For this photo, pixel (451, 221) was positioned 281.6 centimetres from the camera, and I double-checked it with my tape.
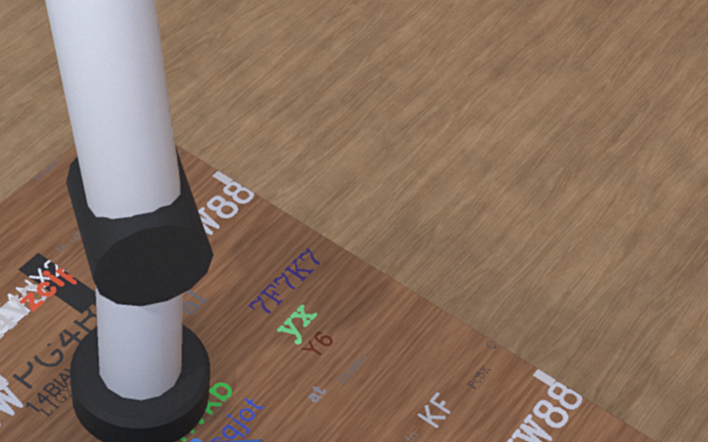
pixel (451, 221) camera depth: 281.6 centimetres
